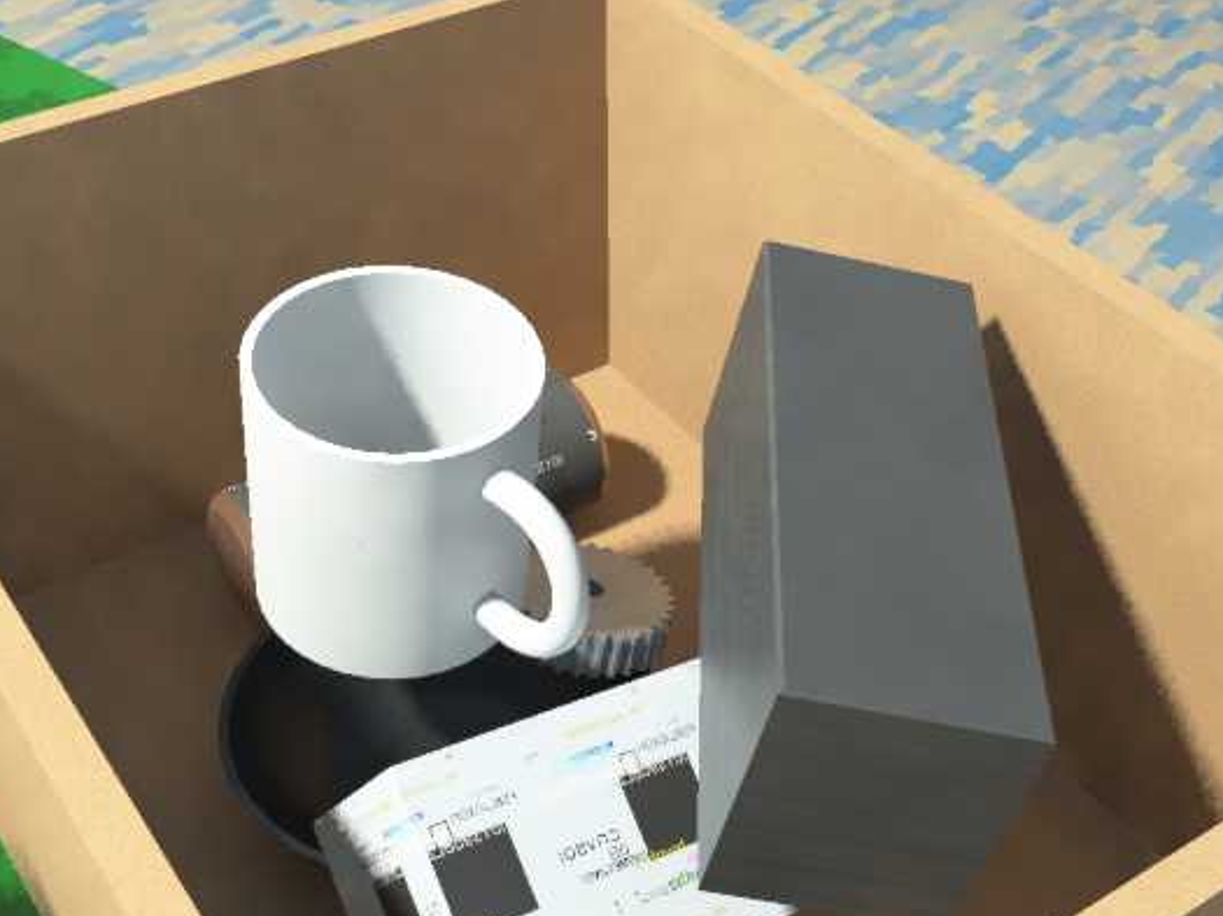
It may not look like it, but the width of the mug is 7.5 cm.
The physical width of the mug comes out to 7.5 cm.
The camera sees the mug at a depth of 44 cm.
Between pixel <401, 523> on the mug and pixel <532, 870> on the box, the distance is 9.5 cm.
